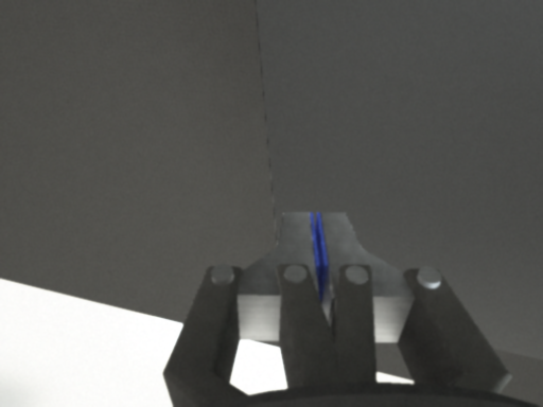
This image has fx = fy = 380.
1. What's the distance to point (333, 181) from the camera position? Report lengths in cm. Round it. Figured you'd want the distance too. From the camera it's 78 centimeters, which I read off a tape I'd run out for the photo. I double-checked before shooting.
78 centimeters
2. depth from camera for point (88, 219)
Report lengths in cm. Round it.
Approximately 351 centimeters
